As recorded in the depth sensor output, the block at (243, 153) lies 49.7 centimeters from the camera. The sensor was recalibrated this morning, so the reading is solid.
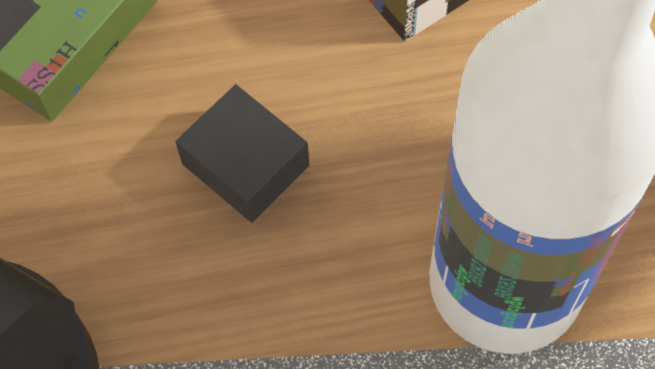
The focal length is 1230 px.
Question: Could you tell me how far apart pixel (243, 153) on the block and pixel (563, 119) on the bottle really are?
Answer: 19.8 centimeters

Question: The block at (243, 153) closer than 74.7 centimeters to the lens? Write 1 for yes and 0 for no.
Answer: 1

